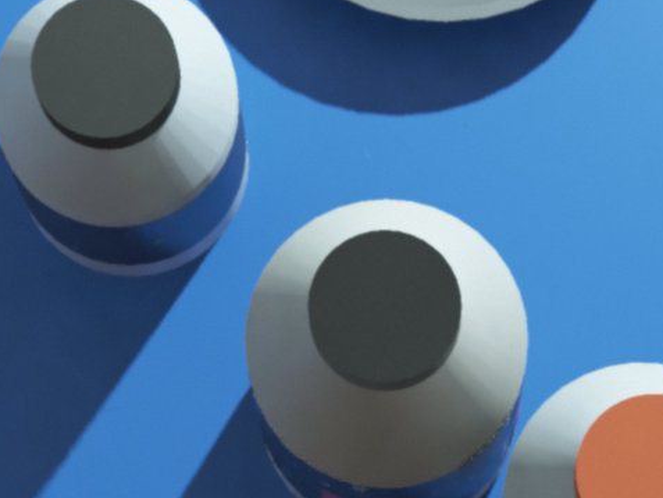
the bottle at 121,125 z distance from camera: 39.8 inches
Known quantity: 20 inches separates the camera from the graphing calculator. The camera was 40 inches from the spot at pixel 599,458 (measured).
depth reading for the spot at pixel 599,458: 40 inches
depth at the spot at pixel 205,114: 43.8 inches
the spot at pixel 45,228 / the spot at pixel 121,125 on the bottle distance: 3.8 inches
